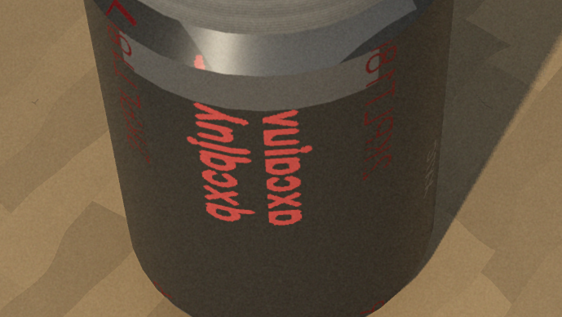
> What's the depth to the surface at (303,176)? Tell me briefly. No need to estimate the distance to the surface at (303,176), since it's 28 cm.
Measured from the camera, the surface at (303,176) is 28 cm away.
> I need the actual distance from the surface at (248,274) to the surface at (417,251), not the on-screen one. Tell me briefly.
Going straight from the surface at (248,274) to the surface at (417,251) covers 4 cm.
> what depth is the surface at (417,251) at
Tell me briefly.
Relative to the camera, the surface at (417,251) sits at a depth of 32.9 cm.
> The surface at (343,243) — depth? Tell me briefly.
The surface at (343,243) is at a depth of 30.2 cm.
